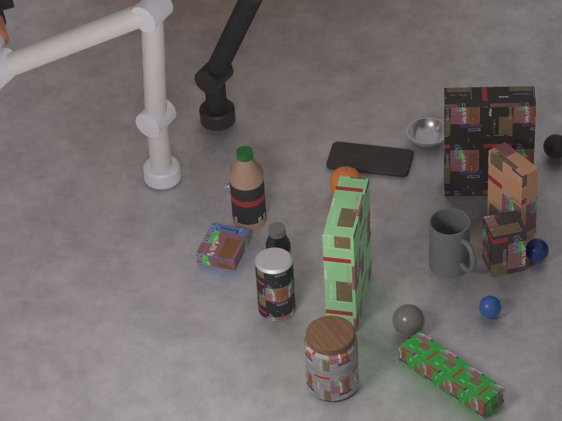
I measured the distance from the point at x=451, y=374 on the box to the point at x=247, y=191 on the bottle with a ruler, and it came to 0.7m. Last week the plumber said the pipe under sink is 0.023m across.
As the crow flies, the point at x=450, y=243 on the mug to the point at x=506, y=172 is 0.2m.
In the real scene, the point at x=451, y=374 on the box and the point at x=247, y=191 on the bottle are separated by 0.7m, point to point.
